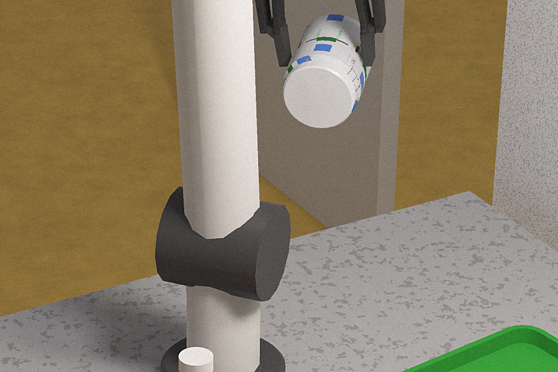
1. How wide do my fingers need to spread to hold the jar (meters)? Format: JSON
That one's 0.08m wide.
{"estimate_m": 0.08}
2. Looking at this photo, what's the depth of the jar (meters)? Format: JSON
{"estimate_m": 2}
